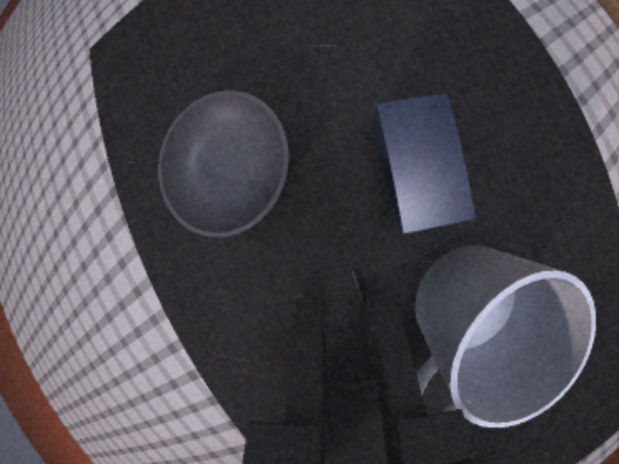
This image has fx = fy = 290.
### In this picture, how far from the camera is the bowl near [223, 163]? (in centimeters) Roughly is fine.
20

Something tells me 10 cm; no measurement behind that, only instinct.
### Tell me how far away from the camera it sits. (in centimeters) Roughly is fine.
20

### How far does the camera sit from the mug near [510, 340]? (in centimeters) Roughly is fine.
15

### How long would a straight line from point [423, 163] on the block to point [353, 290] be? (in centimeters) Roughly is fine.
10

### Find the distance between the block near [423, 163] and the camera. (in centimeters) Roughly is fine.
13

